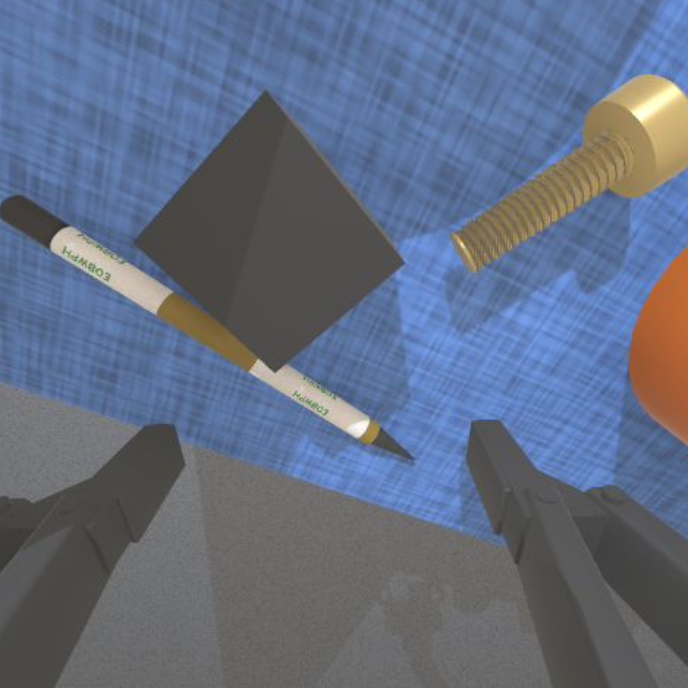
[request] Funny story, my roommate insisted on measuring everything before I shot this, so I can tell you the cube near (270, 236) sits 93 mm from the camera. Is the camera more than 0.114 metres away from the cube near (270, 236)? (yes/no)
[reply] no
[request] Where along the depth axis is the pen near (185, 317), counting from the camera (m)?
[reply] 0.144 metres
